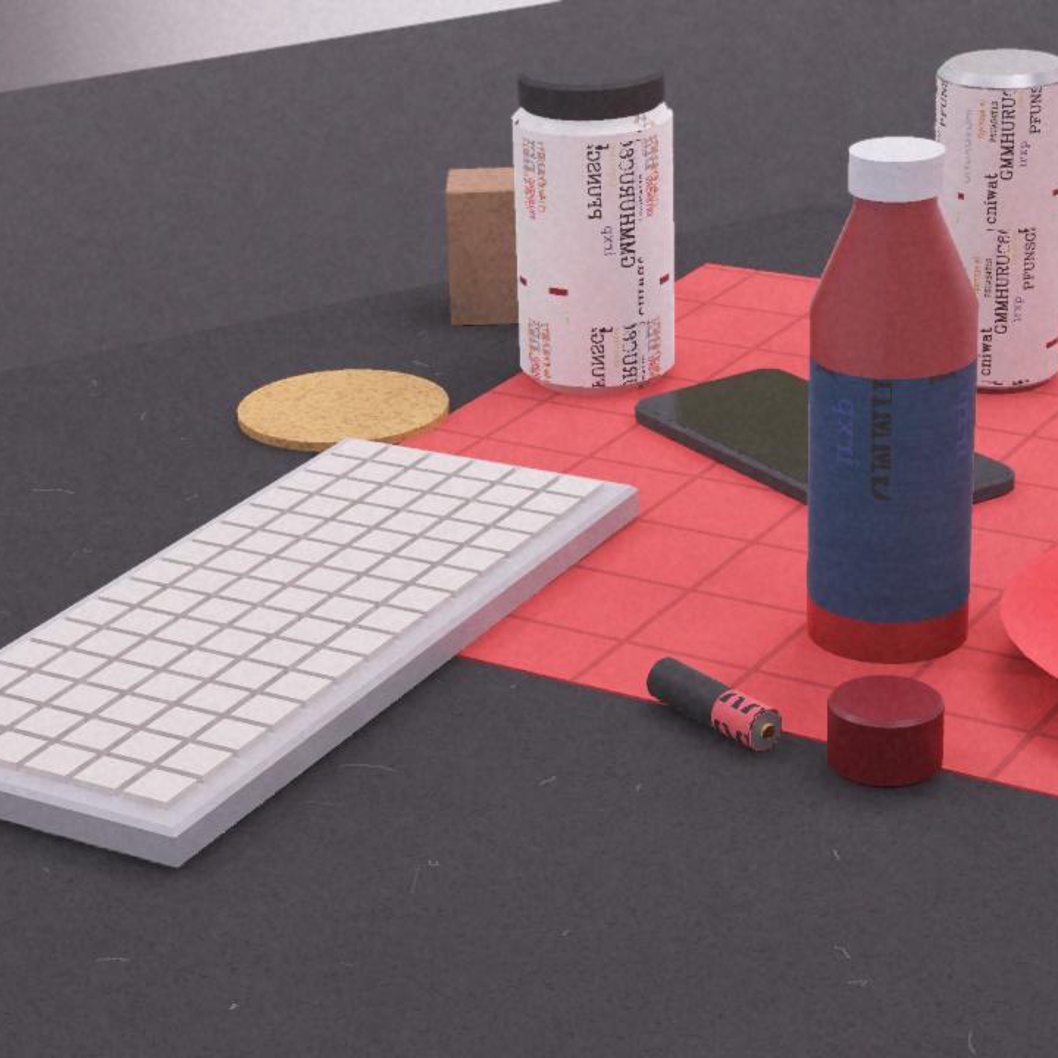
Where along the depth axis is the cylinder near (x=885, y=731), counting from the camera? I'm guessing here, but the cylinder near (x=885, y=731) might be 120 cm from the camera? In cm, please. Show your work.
Real size: about 3.4 cm
Endpoints: (828, 731), (942, 731)
Size in the image = 942 - 828 = 114 px
Focal length: about 2790 px
Distance = focal length * real size / size in the image = 2790 * 3.4 / 114 = 83.2 cm
